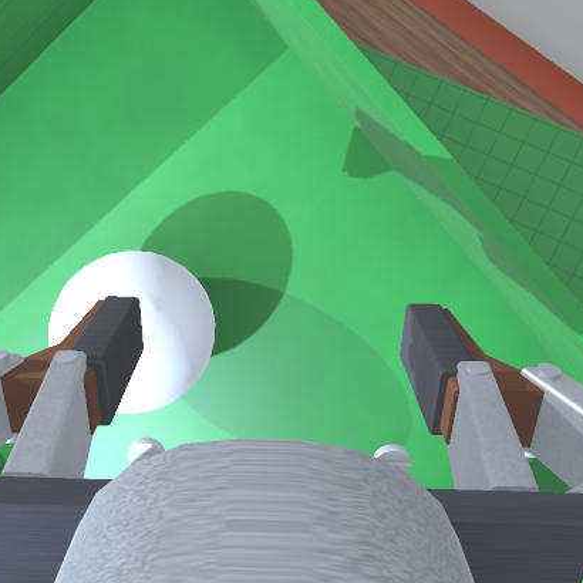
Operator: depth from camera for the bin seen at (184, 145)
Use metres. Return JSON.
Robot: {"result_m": 0.232}
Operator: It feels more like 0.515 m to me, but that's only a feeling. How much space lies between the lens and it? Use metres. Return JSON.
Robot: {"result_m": 0.232}
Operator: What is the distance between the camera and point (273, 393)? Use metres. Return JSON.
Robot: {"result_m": 0.238}
